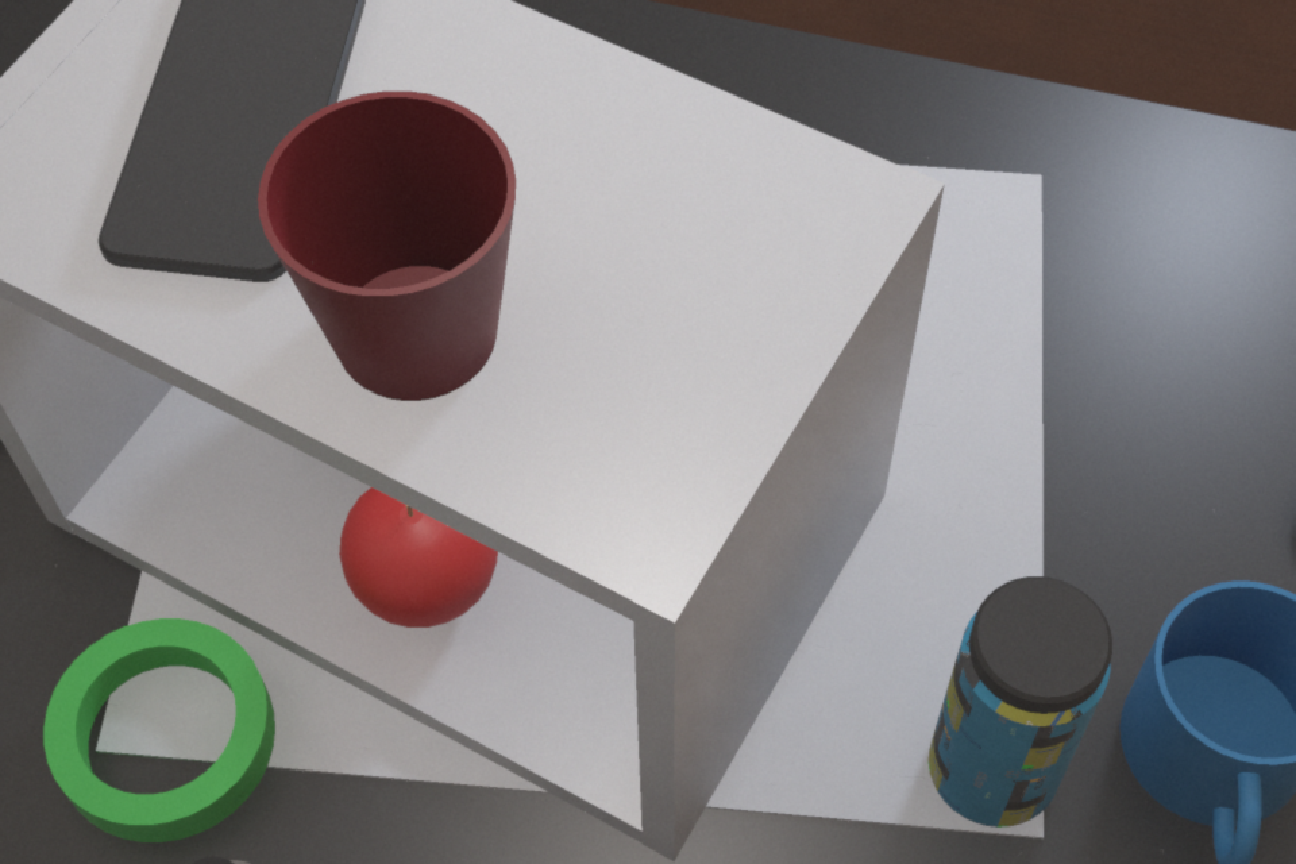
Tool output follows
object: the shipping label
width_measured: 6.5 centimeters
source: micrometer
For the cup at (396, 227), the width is 8.5 centimeters.
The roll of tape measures 10.5 centimeters across.
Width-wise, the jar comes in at 6 centimeters.
